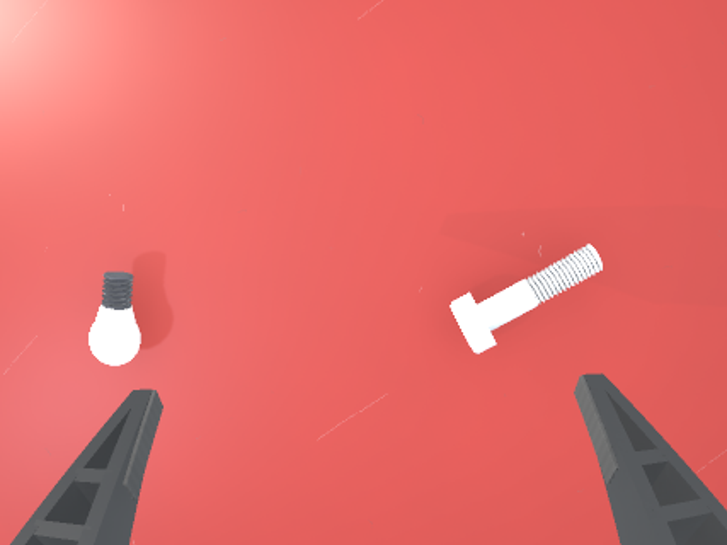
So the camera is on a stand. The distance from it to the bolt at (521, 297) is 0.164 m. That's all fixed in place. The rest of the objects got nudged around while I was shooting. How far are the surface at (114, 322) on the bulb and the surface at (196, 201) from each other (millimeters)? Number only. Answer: 53
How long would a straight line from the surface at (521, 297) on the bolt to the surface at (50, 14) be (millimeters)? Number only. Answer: 218
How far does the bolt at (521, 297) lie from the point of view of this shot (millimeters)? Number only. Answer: 164
